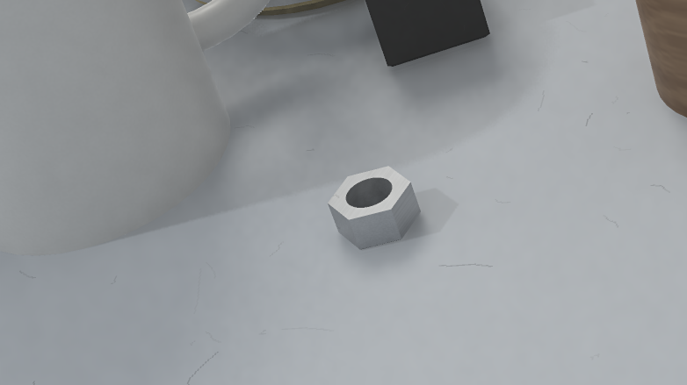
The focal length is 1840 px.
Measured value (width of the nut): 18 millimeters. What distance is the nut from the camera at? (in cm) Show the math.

Actual span = 1.8 cm (as stated)
Edge pixels: (333, 218), (416, 197)
Span in the image = sqrt((416 - 333)**2 + (218 - 197)**2) = 86 px
Depth = focal length * actual span / span in the image = 1840 * 1.8 / 86 = 38.5 cm
